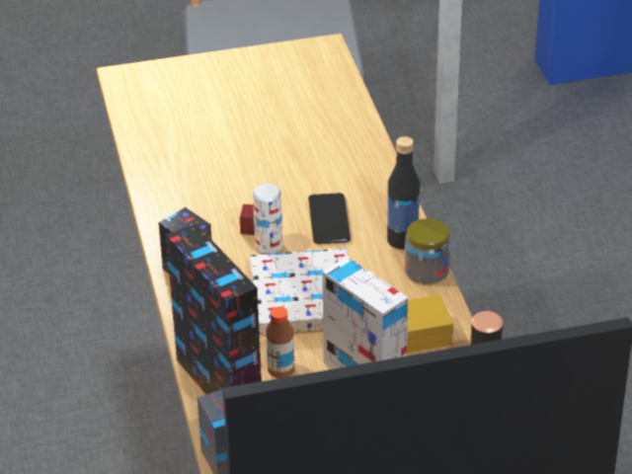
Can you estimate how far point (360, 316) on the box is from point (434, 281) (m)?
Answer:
0.35 metres.
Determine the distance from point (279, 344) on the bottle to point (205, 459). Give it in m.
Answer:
0.24 metres.
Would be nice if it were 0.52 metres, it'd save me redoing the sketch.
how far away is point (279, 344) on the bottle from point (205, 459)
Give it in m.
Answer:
0.24 metres.
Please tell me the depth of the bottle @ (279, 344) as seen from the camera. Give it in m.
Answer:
3.1 metres.
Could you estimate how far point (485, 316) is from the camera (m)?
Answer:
3.06 metres.
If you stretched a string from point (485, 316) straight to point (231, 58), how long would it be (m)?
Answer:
1.11 metres.
